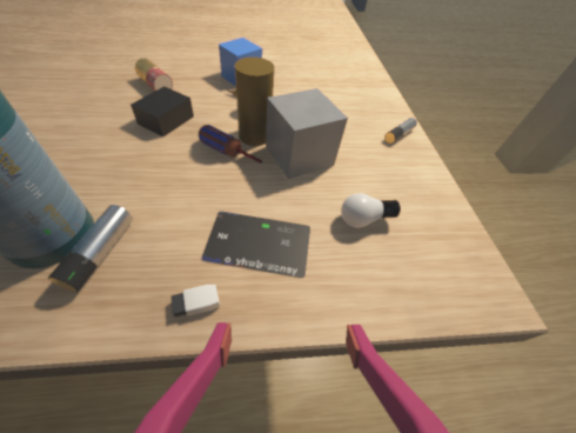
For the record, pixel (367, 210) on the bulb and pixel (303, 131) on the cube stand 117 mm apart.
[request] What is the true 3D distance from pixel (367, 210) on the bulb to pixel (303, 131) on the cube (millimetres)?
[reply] 117 mm
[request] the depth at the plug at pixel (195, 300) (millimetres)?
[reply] approximately 253 mm
